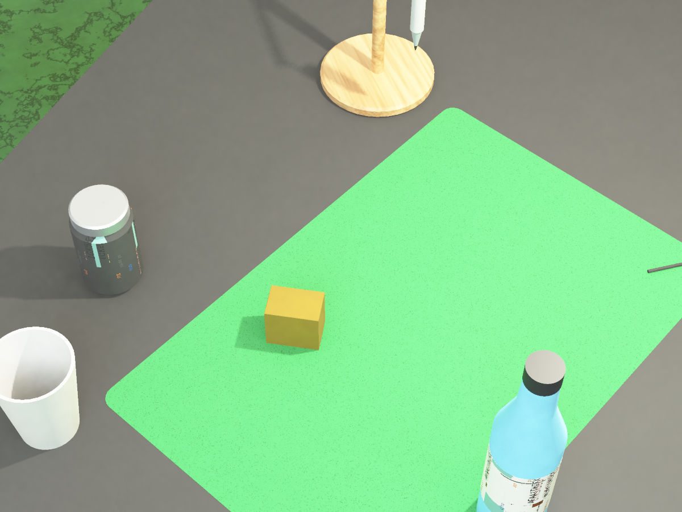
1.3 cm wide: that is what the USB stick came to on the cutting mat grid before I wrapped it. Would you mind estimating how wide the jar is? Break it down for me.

Distance ≈ 118.3 cm
Edges: (74, 247), (136, 231)
Size in the image = √((136 - 74)² + (247 - 231)²) = 64 px
Focal length ≈ 1230 px
Physical size = distance × size in the image / focal length = 118.3 × 64 / 1230 = 6.2 cm
